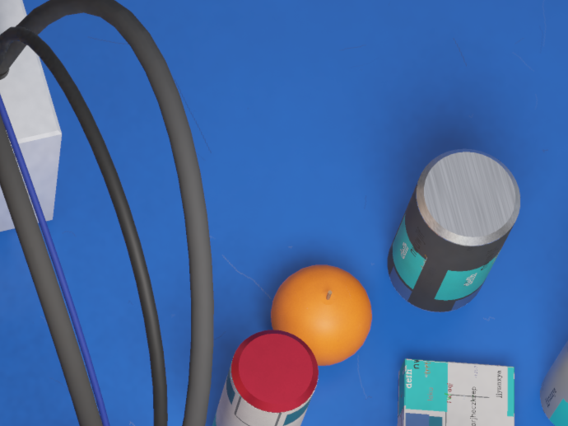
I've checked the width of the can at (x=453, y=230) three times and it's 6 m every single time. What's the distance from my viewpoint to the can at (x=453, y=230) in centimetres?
about 166 cm

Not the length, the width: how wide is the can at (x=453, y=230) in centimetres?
About 6 cm, going by the photo. Is 6 m a typo?

